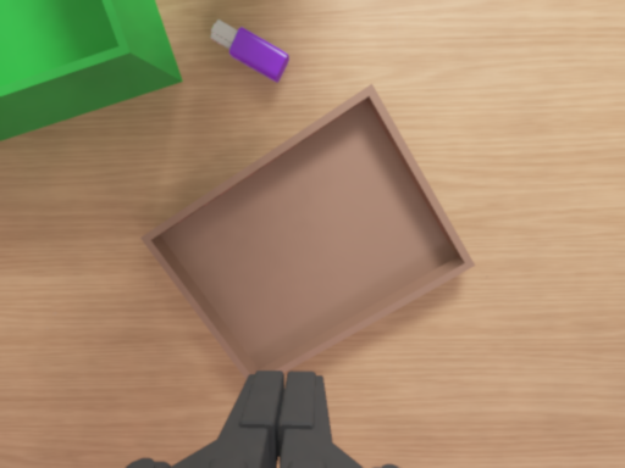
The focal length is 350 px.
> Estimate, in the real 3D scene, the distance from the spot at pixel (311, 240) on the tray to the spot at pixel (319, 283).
0.033 meters
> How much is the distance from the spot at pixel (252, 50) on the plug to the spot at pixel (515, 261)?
0.232 meters
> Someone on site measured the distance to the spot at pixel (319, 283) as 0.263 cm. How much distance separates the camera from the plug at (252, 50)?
0.22 meters
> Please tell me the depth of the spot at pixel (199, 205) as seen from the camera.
0.238 meters
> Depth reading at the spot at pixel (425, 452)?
0.295 meters
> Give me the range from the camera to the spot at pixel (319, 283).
Roughly 0.263 meters. The 0.263 cm figure must have the wrong number or unit.
